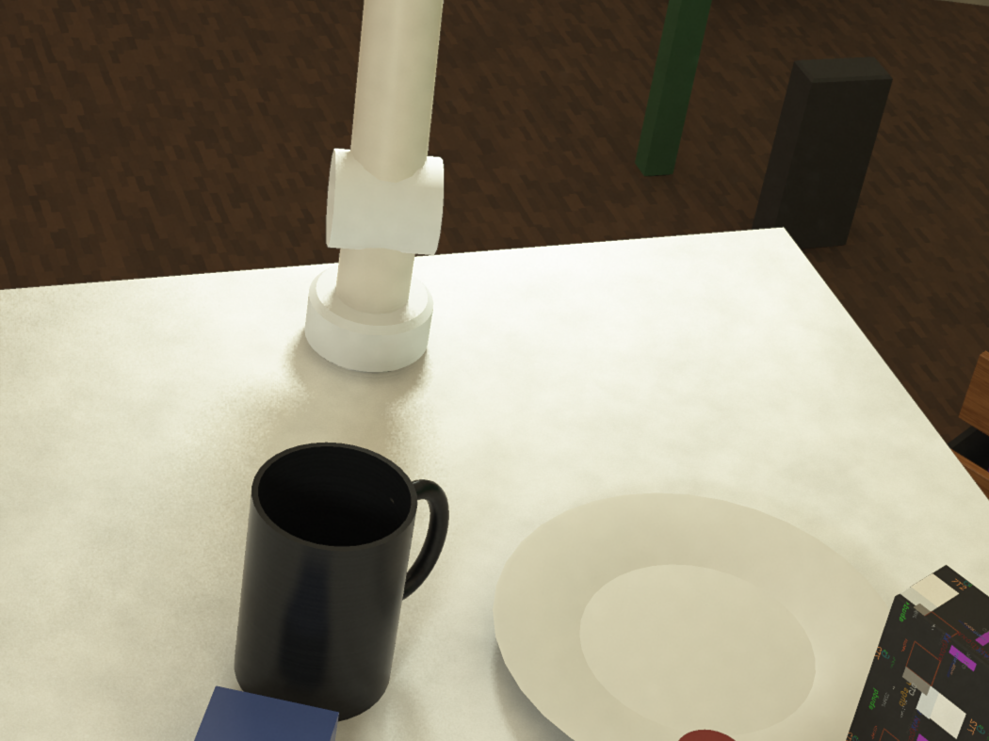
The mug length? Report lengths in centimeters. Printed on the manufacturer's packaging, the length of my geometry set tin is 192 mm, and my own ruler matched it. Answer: 12.6
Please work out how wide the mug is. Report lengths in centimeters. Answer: 7.8
